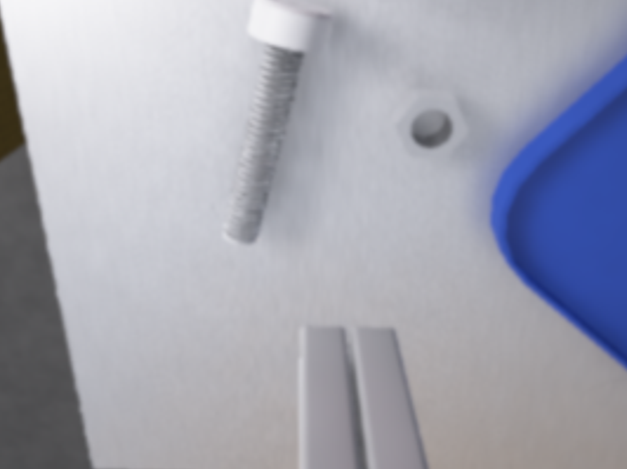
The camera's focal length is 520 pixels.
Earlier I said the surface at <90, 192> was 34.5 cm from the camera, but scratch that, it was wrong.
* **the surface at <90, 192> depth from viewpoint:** 23.9 cm
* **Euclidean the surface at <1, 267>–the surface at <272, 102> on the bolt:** 117.3 cm
